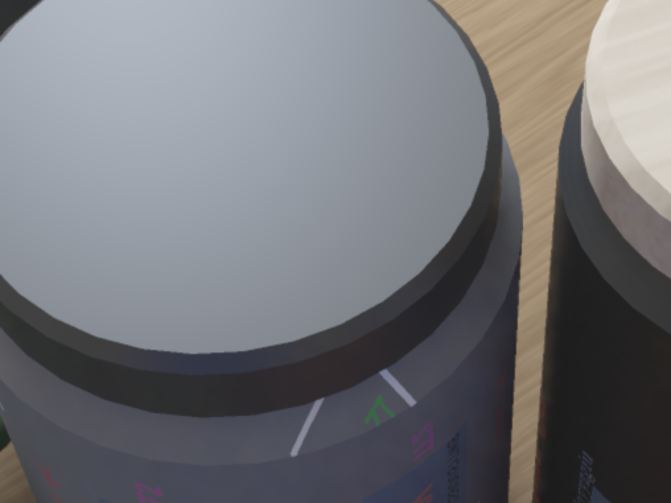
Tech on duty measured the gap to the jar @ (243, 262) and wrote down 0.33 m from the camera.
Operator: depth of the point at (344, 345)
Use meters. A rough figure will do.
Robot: 0.32
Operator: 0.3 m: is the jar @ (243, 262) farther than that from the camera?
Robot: yes
